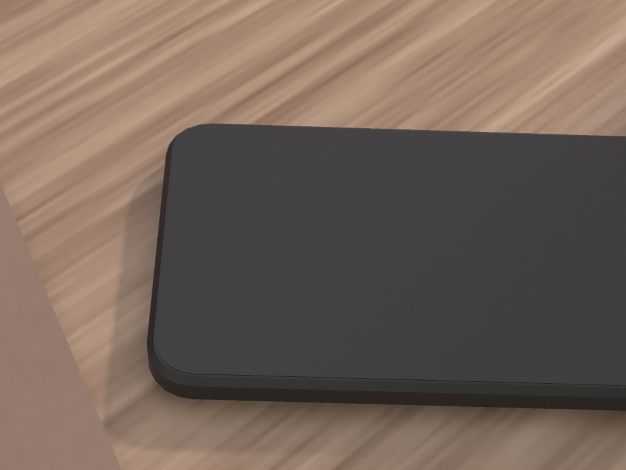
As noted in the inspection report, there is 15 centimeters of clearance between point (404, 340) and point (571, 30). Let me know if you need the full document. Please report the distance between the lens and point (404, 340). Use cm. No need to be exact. about 38 centimeters
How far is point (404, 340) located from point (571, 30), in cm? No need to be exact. 15 centimeters
